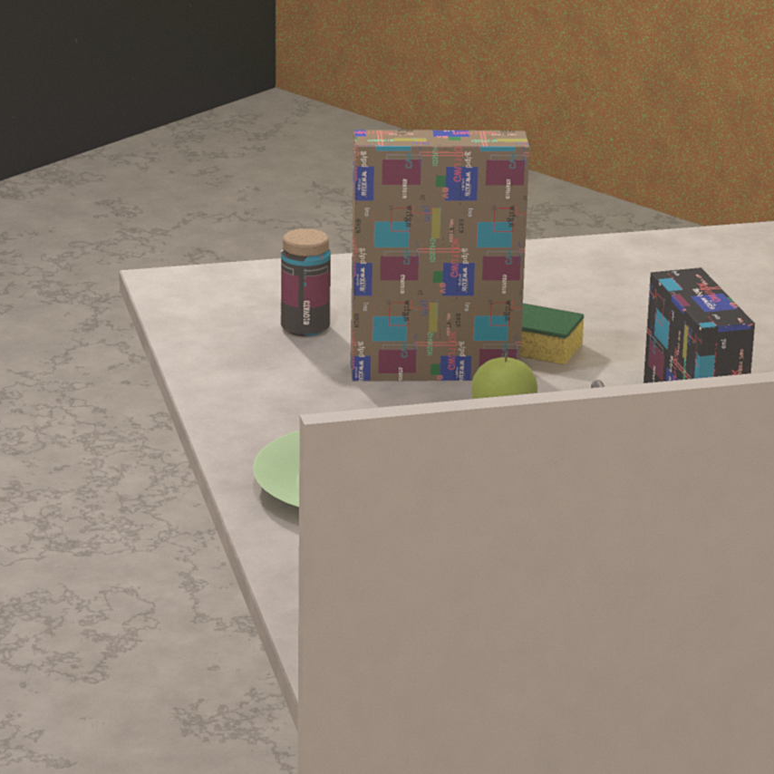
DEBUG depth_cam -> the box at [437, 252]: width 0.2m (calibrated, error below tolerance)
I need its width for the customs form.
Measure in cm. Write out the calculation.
Actual size ≈ 20.0 cm (given)
Answer: 20.0 cm
